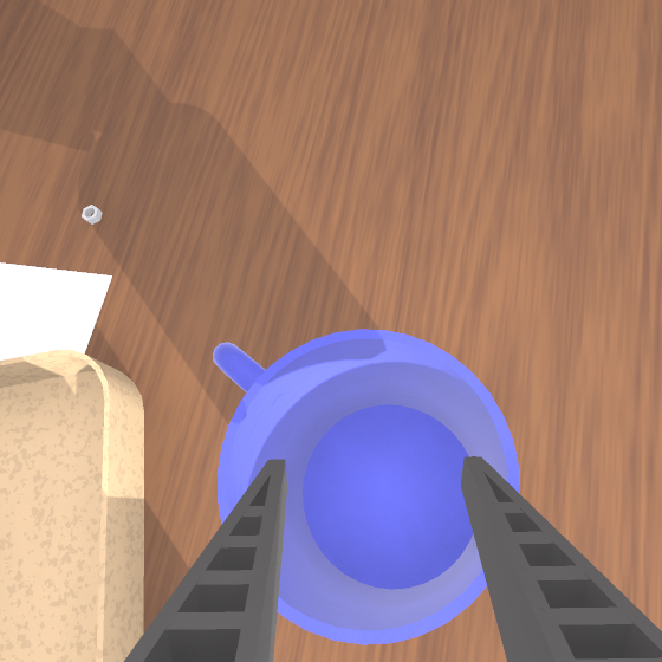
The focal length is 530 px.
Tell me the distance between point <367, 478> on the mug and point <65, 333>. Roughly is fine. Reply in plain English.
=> Close to 19 cm.
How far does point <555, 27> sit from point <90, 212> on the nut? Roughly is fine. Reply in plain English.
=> Roughly 30 cm.
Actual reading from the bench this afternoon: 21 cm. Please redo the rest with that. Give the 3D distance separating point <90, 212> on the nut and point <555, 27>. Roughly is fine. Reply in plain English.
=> I get 21 cm.
